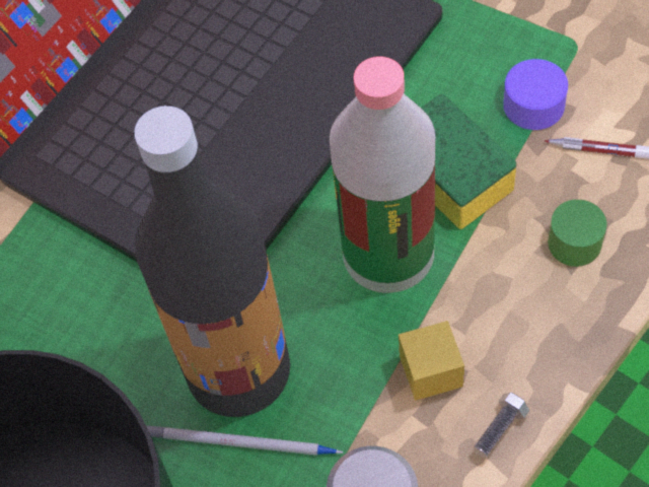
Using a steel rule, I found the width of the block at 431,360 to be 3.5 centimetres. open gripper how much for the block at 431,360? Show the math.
Real span ≈ 3.5 cm, as given
There's nothing to calculate: the width is 3.5 cm.
